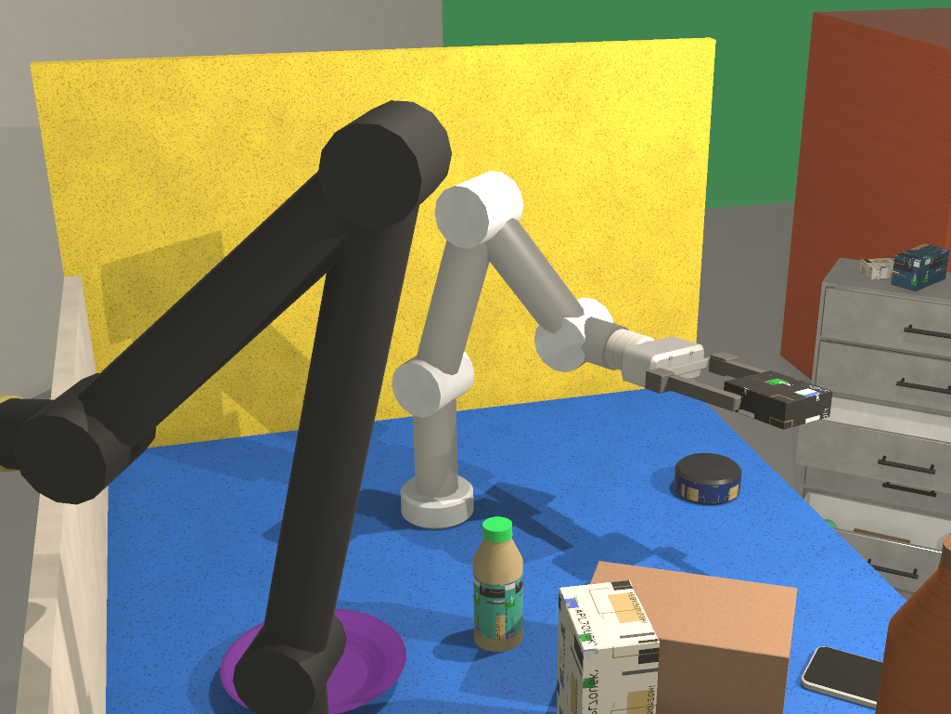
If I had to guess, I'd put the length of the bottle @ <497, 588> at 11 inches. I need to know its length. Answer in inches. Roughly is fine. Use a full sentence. The longest visible dimension of the bottle @ <497, 588> is 6 inches.
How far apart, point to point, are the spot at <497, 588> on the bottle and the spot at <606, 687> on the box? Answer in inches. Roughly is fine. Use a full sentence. A straight line from the spot at <497, 588> on the bottle to the spot at <606, 687> on the box would be 9 inches long.
